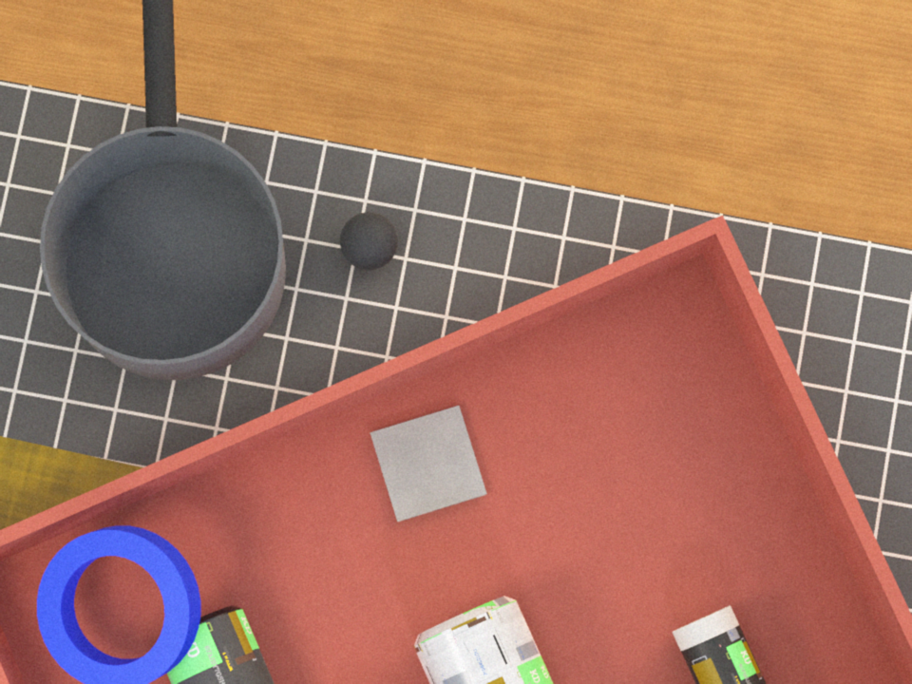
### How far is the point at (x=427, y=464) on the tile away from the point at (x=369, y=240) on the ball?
Close to 0.17 metres.

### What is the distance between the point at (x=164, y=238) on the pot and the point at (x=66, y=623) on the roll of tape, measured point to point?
About 0.3 metres apart.

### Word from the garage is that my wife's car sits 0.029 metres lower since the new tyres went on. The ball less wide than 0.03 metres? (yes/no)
No.

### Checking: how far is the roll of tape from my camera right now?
About 1.61 metres from the camera.

